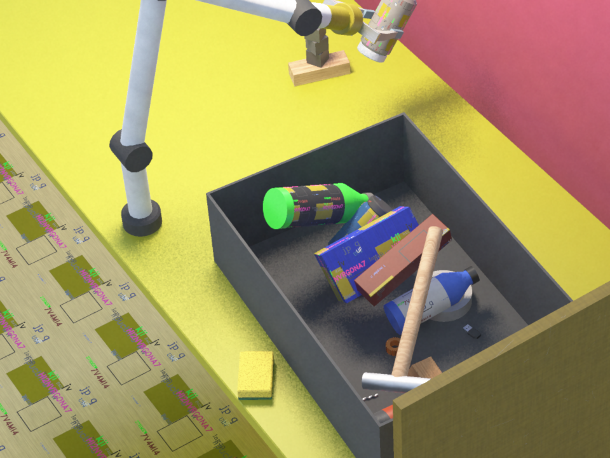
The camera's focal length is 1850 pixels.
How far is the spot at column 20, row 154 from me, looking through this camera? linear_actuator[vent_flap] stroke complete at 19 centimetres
483 centimetres
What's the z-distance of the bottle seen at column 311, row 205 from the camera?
316 centimetres
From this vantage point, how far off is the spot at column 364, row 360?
316 centimetres
